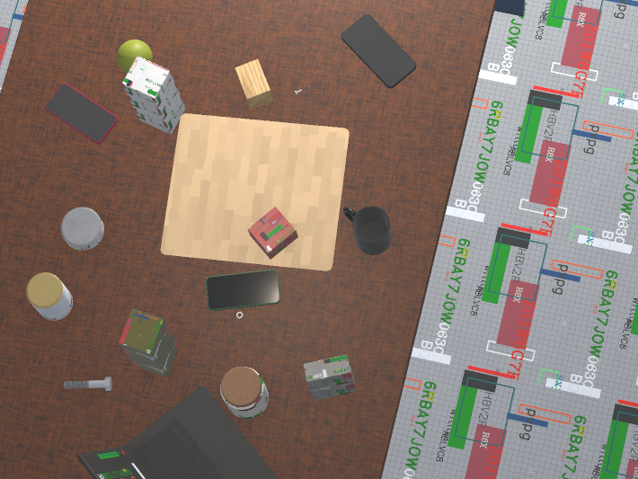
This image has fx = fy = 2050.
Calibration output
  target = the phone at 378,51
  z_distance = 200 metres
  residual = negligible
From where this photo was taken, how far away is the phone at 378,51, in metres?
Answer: Roughly 4.24 metres. The 200 metres figure must have the wrong number or unit.
